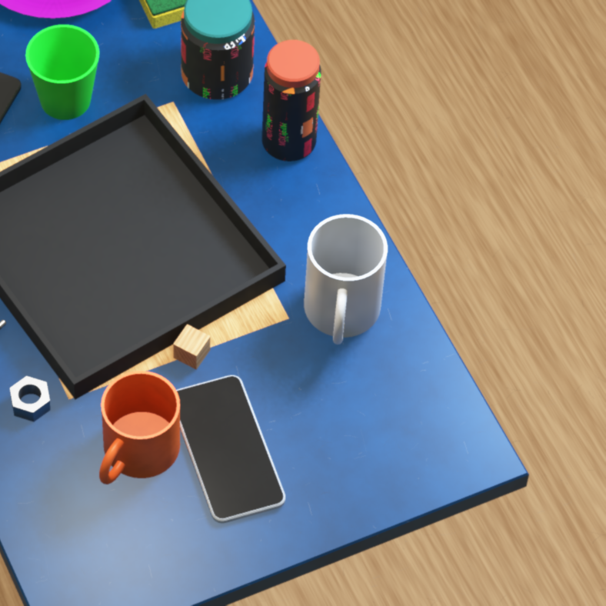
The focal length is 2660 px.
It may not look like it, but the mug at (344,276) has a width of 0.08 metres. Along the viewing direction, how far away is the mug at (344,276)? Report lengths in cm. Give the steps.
Real size = 8.0 cm, as given
Edges: (306, 276), (383, 282)
Size in the image = sqrt((383 - 306)^2 + (282 - 276)^2) = 77 px
Depth = focal length * real size / size in the image = 2660 * 8.0 / 77 = 276.4 cm
